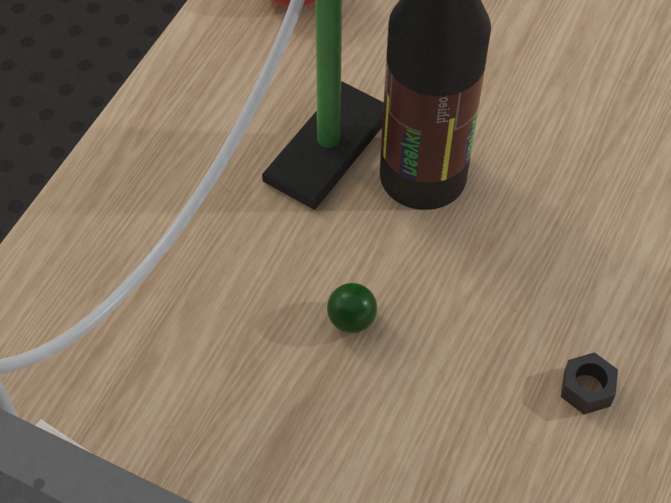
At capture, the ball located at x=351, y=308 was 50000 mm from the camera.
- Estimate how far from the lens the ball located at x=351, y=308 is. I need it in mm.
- It looks closer to 950 mm, so I'd double-check that 50000 mm.
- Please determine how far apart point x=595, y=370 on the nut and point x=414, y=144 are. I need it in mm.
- ~226 mm
